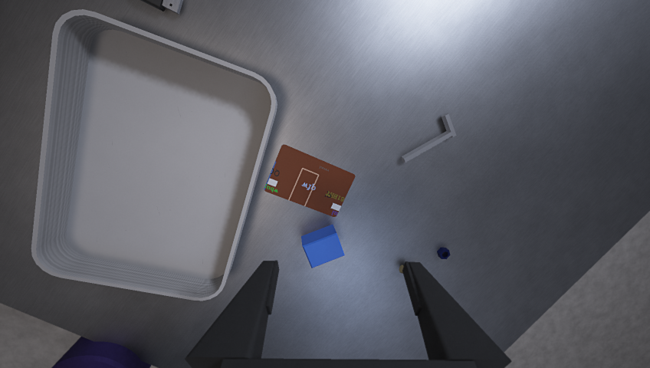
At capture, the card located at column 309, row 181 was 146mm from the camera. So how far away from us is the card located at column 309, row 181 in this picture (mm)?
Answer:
146mm
